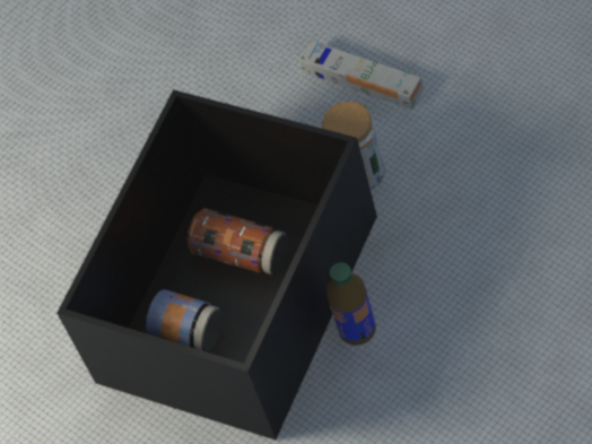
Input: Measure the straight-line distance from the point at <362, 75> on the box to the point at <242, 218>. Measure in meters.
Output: Straight line: 0.3 meters.
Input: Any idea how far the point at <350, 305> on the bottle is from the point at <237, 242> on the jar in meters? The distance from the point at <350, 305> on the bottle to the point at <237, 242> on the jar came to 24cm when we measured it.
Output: The stated value is 0.24 meters.
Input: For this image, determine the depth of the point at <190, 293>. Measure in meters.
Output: That's 3.18 meters.
